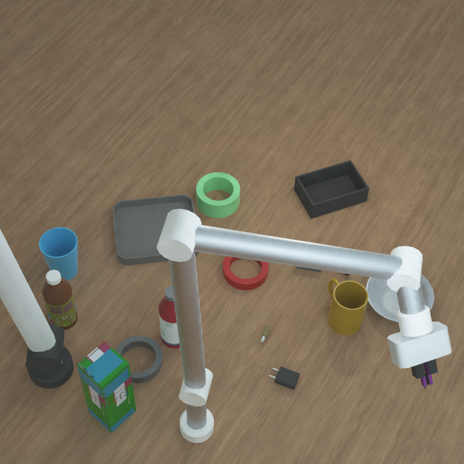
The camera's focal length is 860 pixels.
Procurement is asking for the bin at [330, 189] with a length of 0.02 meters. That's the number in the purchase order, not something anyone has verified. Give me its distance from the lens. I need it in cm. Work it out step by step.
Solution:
Physical span ≈ 17.0 cm
Edges: (299, 198), (363, 179)
Apparent span = √((363 - 299)² + (198 - 179)²) = 67 px
Depth = focal length · physical span / apparent span = 860 · 17.0 / 67 = 218.2 cm
